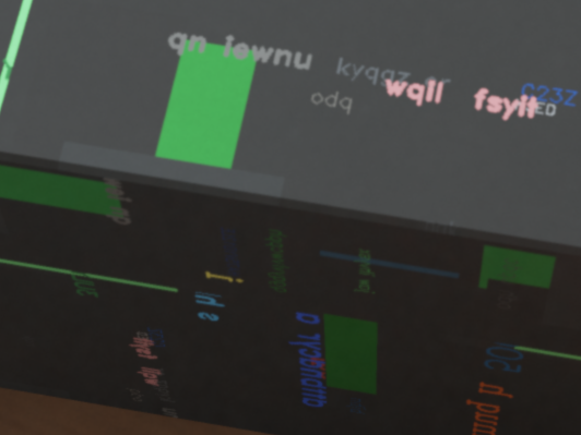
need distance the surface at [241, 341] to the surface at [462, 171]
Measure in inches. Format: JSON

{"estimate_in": 2.1}

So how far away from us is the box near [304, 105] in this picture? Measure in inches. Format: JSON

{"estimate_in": 9.4}

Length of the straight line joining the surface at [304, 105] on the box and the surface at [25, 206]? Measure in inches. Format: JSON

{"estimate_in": 1.5}

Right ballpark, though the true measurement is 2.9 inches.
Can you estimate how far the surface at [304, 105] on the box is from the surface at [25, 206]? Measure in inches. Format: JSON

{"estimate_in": 2.9}

